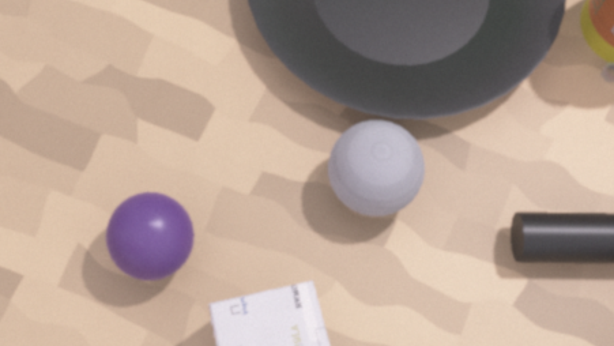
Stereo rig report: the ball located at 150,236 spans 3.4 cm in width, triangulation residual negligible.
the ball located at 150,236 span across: 3.4 cm
